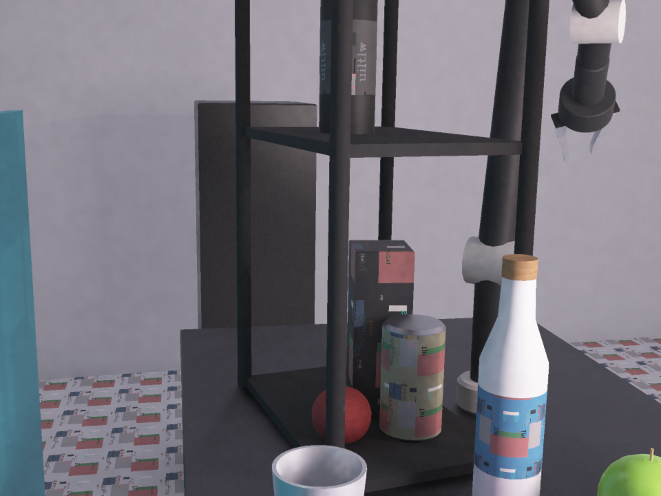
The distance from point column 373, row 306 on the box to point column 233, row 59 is 232 cm.
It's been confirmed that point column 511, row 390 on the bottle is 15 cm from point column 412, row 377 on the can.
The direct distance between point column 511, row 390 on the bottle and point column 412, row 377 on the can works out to 15 cm.
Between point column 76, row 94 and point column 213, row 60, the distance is 51 cm.
